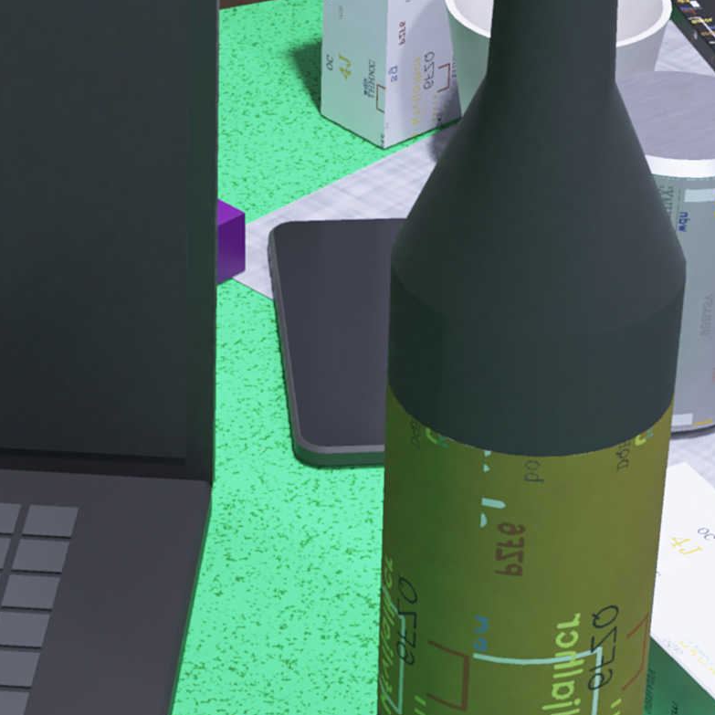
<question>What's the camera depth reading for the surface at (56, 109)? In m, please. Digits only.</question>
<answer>0.861</answer>
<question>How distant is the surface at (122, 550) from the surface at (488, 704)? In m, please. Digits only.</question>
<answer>0.188</answer>
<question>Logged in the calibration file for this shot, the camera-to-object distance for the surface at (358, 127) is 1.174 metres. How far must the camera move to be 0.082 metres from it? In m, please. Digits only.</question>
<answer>1.092</answer>
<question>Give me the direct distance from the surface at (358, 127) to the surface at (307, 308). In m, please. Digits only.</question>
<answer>0.157</answer>
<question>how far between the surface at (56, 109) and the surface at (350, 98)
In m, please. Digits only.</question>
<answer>0.304</answer>
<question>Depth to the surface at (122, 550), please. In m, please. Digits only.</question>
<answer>0.904</answer>
